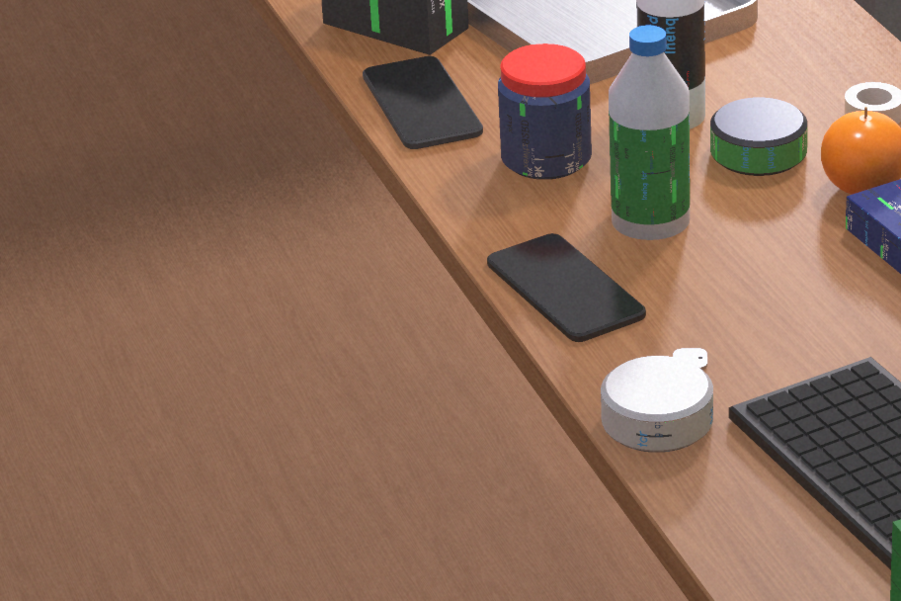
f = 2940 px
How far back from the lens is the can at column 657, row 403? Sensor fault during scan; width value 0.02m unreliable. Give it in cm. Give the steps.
True size ≈ 8.4 cm
Opposite edges: (601, 404), (712, 404)
Size in pixels = 712 - 601 = 111 px
Depth = focal length * true size / size in pixels = 2940 * 8.4 / 111 = 222.5 cm
